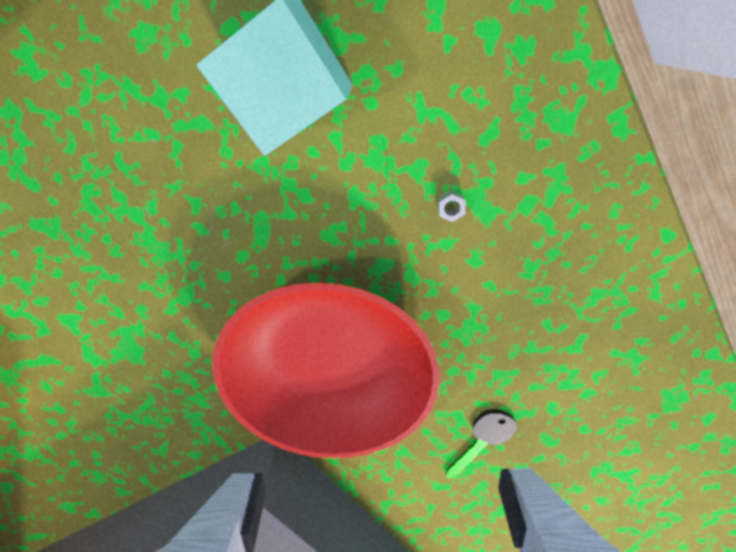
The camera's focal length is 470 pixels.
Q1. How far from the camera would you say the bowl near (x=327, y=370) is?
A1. Approximately 223 mm.

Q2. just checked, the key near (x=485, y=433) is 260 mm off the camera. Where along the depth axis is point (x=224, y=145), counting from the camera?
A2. The depth is 191 mm.

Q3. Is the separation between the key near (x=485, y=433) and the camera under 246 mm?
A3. no

